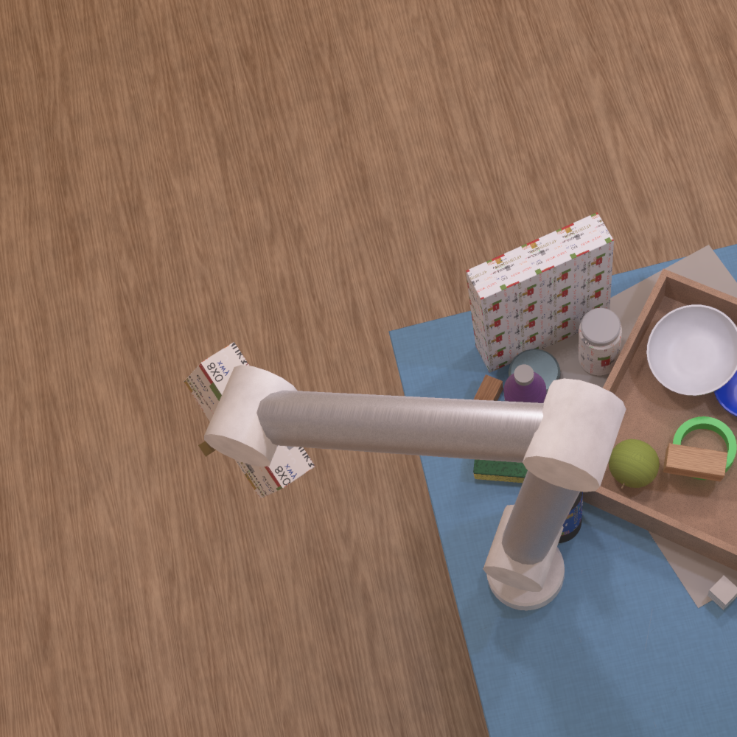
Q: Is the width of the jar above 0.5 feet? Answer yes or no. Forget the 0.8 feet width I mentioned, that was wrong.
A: No.
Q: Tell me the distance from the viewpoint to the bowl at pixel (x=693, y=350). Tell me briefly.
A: About 8.1 feet.
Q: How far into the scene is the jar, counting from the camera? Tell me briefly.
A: Estimated at 7.9 feet.
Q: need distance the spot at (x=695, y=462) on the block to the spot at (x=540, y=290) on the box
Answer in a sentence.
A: I get 1.2 feet.
